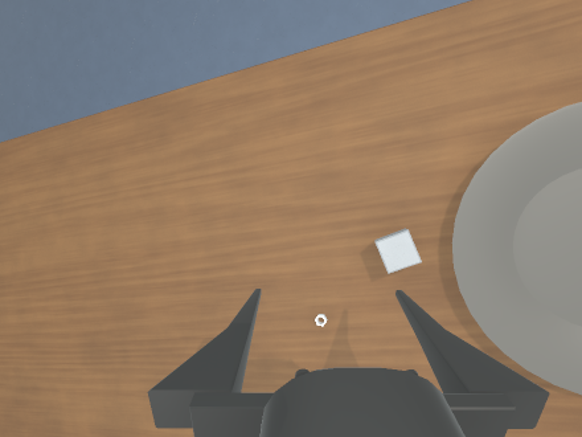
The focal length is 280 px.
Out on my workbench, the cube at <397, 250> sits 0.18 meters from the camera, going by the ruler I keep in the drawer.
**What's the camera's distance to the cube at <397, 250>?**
Depth: 0.18 meters.

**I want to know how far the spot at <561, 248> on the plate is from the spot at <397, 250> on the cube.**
It comes to 0.103 meters.

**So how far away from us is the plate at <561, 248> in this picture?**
Depth: 0.169 meters.

